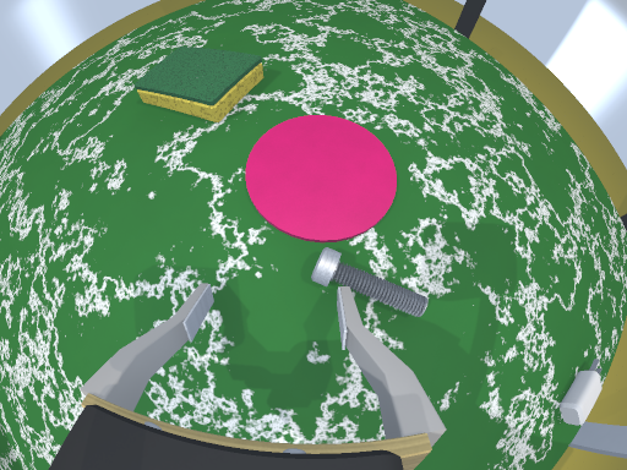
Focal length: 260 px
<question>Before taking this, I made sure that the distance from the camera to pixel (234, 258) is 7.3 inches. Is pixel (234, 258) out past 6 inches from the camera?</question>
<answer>Yes</answer>
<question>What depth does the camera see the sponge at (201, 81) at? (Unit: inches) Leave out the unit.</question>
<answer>8.4</answer>
